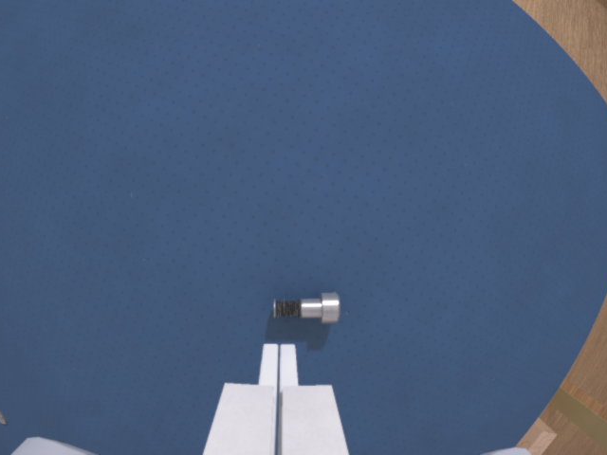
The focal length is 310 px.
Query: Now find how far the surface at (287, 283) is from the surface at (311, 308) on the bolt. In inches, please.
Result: approximately 0.9 inches
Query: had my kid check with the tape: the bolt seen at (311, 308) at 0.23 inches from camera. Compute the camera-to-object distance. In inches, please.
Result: I think there's been a mix-up: it looks like 6.8 inches, not 0.23 inches.
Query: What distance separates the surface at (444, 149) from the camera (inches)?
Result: approximately 7.3 inches
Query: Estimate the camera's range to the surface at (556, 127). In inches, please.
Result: approximately 7.5 inches
